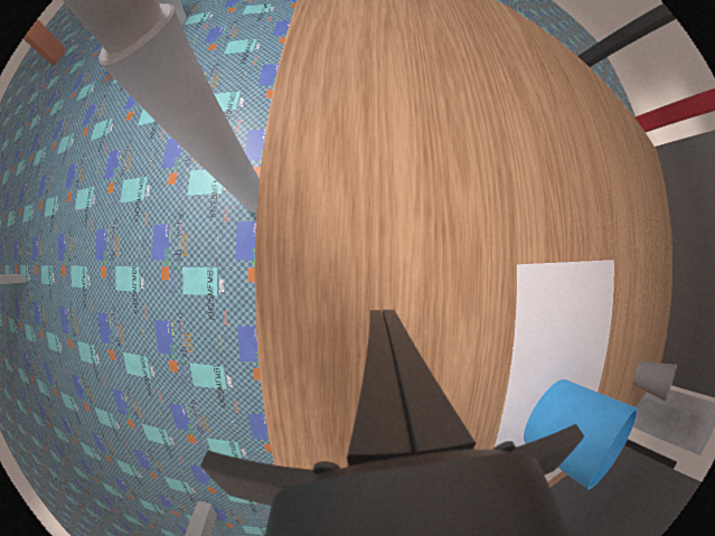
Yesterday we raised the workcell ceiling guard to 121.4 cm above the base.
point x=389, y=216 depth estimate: 15.4 cm
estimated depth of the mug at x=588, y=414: 12.9 cm
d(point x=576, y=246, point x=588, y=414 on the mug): 16.7 cm
